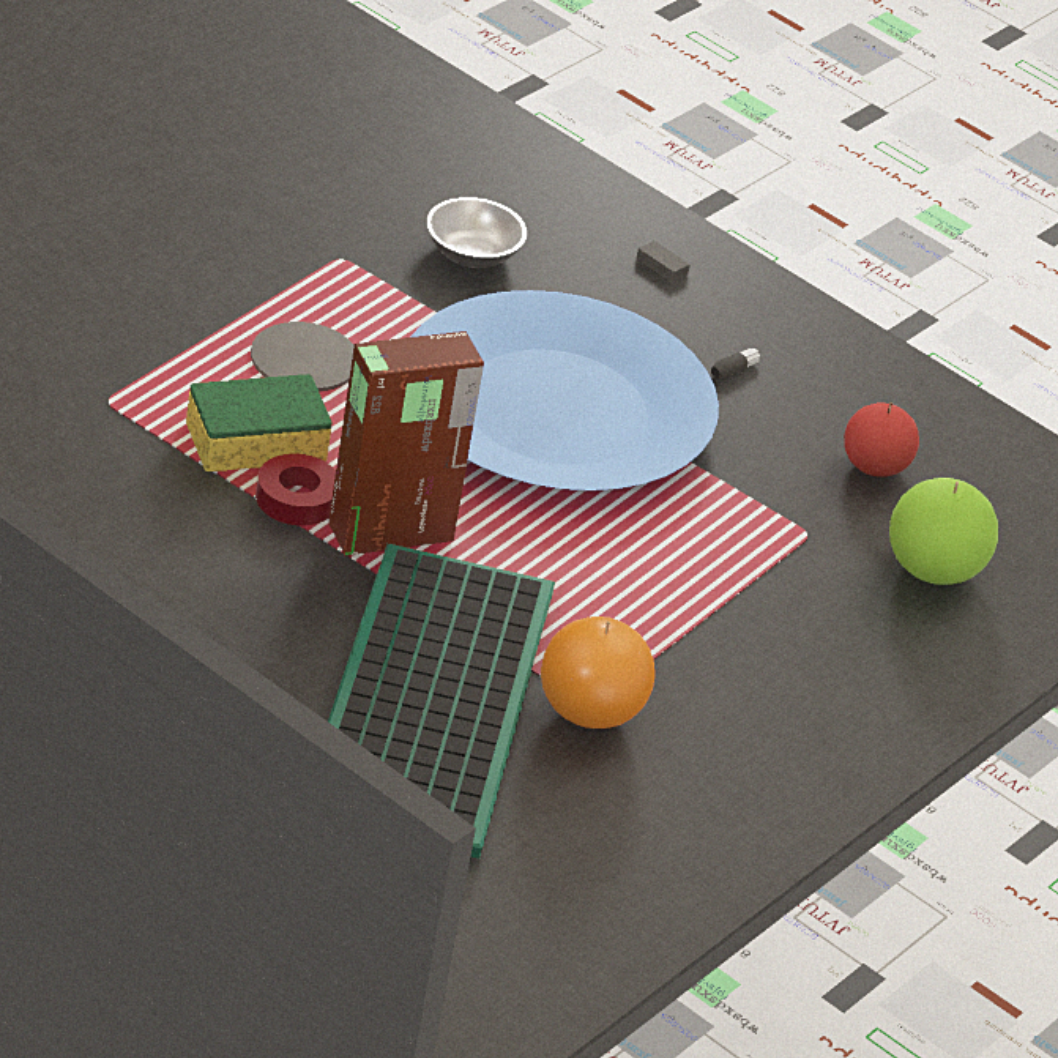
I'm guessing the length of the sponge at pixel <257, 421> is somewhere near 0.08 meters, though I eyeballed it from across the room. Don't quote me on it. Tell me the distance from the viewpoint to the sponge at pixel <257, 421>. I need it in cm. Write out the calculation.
Real span ~ 10.7 cm
Edges: (188, 428), (328, 417)
Apparent span = sqrt((328 - 188)**2 + (428 - 417)**2) = 140 px
Focal length ~ 3960 px
Distance = focal length * real span / apparent span = 3960 * 10.7 / 140 = 302.7 cm
